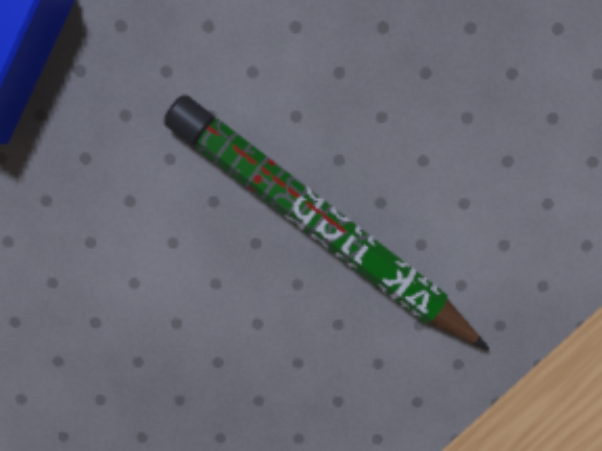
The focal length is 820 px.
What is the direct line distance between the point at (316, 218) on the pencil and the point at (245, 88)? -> 1.5 inches
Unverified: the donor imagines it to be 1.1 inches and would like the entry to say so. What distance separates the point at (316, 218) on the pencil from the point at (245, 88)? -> 1.5 inches
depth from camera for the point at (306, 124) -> 8.3 inches
